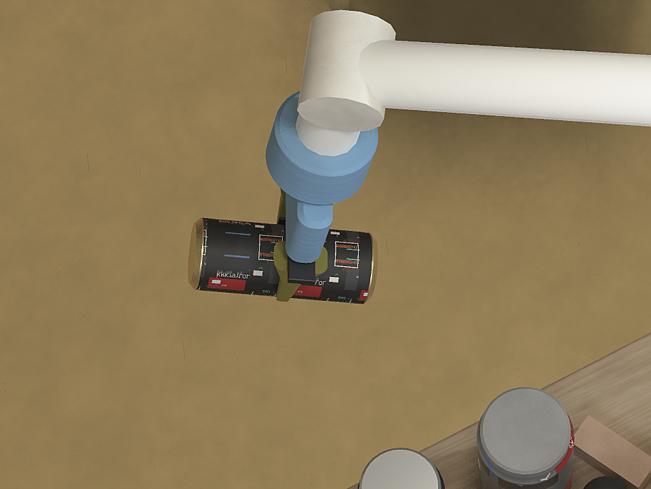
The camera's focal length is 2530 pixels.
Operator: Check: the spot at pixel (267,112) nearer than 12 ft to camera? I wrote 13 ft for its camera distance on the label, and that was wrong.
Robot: Yes
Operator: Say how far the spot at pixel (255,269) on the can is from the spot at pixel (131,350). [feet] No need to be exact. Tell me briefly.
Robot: Approximately 4 ft.
